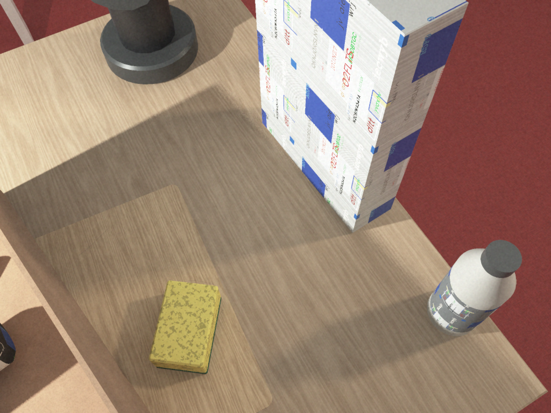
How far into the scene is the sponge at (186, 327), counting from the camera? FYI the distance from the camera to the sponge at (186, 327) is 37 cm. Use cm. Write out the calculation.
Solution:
Depth ≈ 37.0 cm, as given
Answer: 37.0 cm
